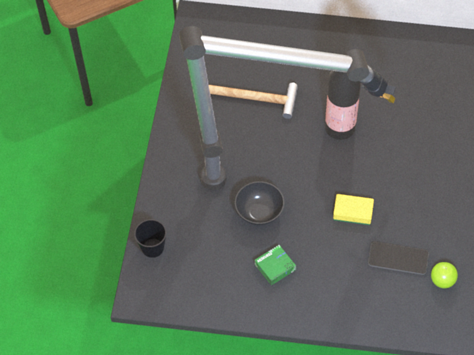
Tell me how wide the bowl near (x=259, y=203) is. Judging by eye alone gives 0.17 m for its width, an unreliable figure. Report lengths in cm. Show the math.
Distance ≈ 306.7 cm
Endpoints: (235, 203), (283, 203)
Span in pixels = 283 − 235 = 48 px
Focal length ≈ 1130 px
True span = distance × span in pixels ÷ focal length = 306.7 × 48 ÷ 1130 = 13.0 cm
